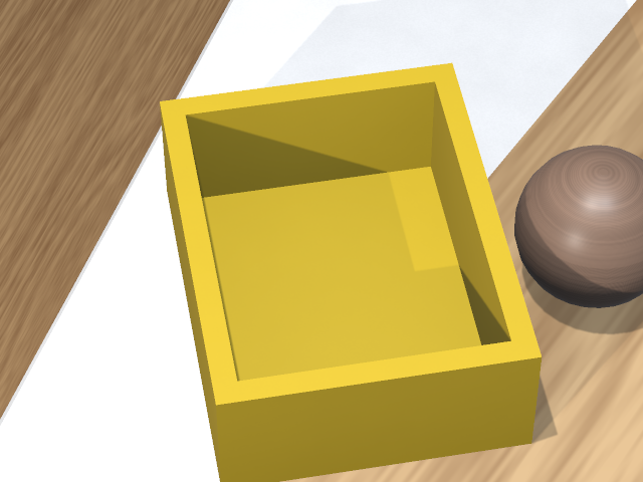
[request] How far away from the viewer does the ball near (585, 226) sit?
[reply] Looks like 29.2 inches.
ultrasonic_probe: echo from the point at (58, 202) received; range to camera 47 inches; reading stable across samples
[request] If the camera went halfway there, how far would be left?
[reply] That comes to 23.5 inches.
